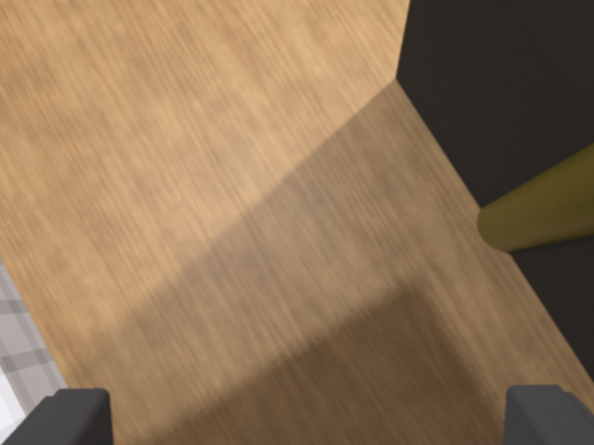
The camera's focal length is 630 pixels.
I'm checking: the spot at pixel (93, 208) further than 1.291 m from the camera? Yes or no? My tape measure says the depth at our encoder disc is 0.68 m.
no

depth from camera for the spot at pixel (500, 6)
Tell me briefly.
The depth at the spot at pixel (500, 6) is 0.543 m.

